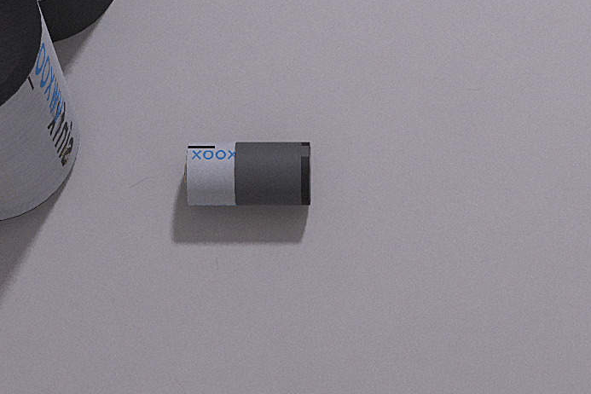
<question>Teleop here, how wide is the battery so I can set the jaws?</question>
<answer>About 25 mm</answer>
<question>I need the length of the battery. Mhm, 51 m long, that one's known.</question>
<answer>About 51 mm, going by the photo. Is 51 m a typo?</answer>
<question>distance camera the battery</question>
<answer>About 730 mm</answer>
